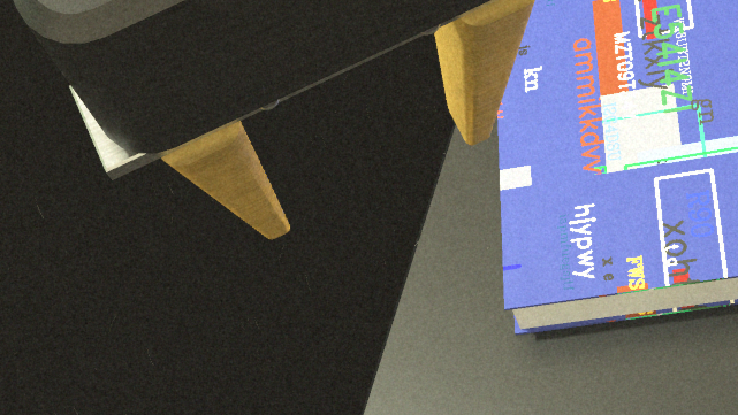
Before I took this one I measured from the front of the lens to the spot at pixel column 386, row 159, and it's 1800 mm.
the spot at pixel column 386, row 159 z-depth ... 1800 mm
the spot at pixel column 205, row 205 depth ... 1444 mm
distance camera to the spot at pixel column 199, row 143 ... 392 mm
